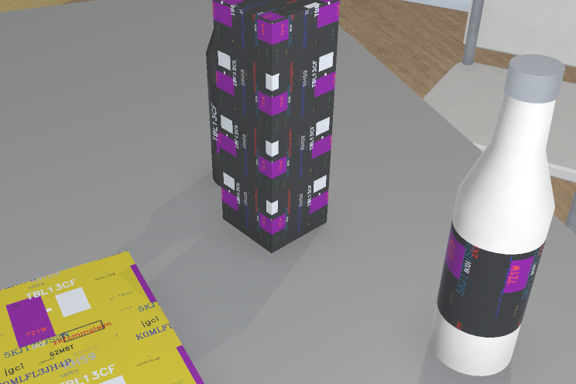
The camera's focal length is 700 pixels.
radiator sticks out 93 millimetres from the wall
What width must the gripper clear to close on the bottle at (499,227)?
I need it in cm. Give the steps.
Depth ≈ 44.9 cm
Edge pixels: (456, 201), (549, 227)
Span in the image = √((549 - 456)² + (227 - 201)²) = 97 px
Physical span = depth × span in the image / focal length = 44.9 × 97 / 700 = 6.2 cm
